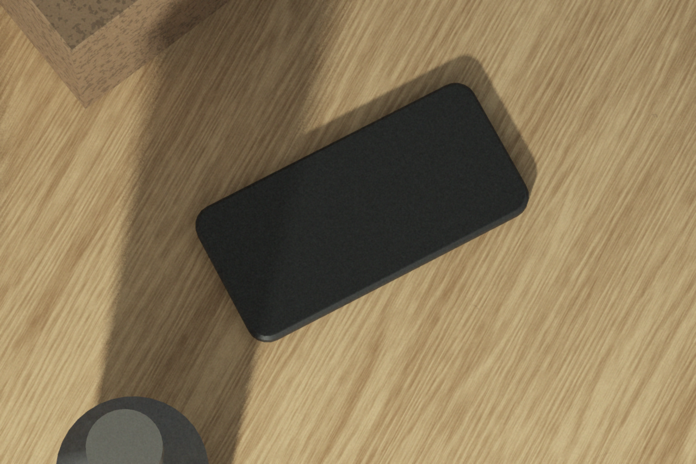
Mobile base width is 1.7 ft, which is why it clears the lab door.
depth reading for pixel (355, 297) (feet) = 5
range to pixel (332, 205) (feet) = 5
